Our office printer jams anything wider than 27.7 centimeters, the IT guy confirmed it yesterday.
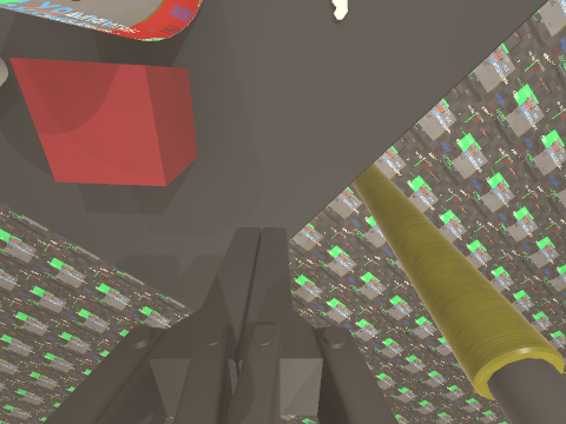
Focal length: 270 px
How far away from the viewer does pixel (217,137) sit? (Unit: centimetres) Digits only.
18.2
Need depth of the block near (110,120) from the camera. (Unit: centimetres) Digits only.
12.6
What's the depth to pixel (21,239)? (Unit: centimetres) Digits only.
106.3
